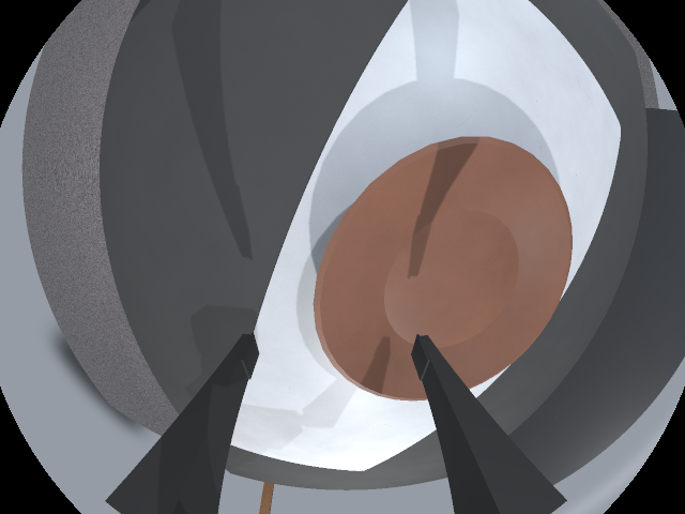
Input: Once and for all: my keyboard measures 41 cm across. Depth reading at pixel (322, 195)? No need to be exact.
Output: Close to 10 cm.
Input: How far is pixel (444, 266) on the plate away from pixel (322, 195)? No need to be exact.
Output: Approximately 7 cm.
